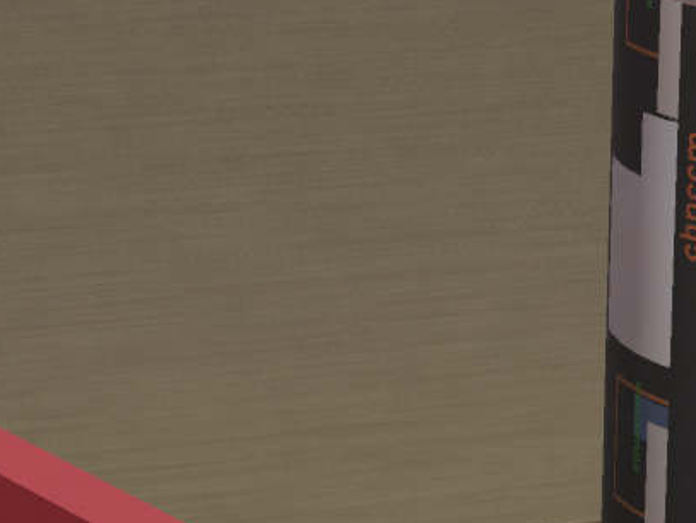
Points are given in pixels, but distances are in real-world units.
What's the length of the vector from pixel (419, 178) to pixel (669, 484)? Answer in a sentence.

I get 105.6 inches.

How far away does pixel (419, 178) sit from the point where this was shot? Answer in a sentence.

I'd say 123.3 inches.

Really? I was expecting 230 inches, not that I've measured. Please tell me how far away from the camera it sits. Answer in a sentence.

It's 123.3 inches away.

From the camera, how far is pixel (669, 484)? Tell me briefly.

17.8 inches.

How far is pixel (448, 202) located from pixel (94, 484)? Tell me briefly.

~102.3 inches

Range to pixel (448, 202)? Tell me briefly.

About 119.8 inches from the camera.

